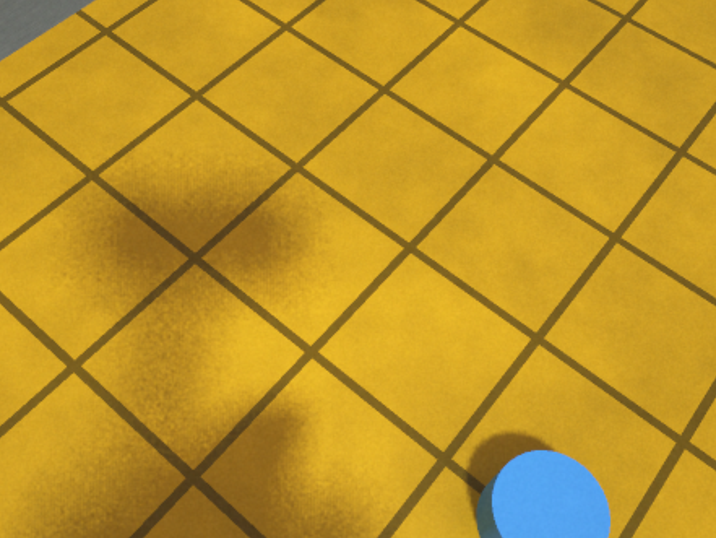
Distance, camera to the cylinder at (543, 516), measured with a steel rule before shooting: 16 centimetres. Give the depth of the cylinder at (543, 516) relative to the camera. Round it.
16 centimetres
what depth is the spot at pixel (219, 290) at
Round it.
approx. 20 centimetres
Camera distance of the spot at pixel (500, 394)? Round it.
approx. 19 centimetres
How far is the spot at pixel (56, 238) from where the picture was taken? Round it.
approx. 20 centimetres
